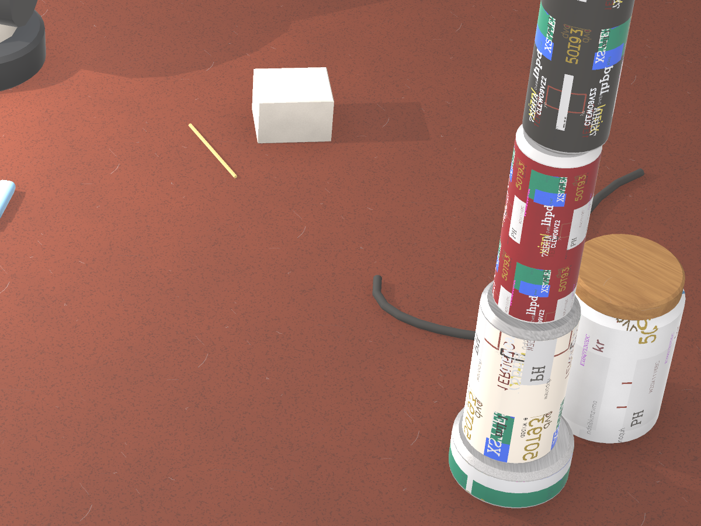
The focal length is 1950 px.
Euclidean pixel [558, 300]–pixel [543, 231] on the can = 61mm
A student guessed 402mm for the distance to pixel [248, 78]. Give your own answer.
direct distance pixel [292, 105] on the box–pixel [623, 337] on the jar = 419mm
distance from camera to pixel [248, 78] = 1715mm
